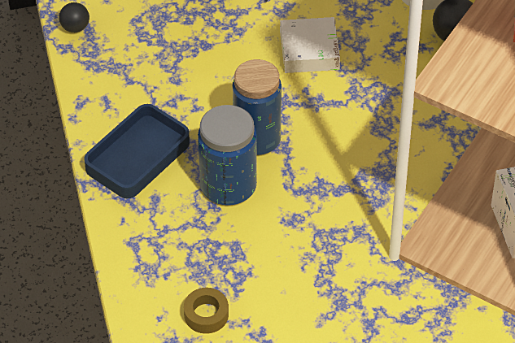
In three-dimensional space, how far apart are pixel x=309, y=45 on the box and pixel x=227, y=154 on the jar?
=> 0.29 m
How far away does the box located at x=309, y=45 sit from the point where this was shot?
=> 2.45 m
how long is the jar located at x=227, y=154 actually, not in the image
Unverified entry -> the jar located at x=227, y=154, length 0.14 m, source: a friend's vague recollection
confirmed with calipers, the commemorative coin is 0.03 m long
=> 0.13 m
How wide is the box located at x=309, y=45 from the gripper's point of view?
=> 0.08 m
